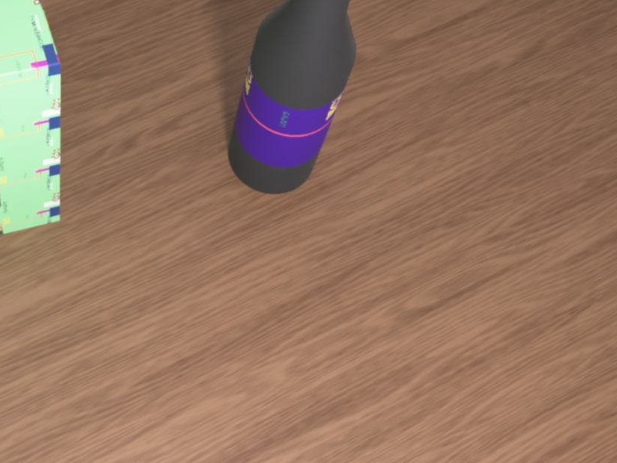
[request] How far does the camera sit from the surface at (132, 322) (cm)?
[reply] 81.8
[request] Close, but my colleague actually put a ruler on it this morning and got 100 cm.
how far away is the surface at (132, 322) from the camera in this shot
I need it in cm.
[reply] 100
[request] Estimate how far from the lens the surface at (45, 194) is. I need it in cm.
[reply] 97.2
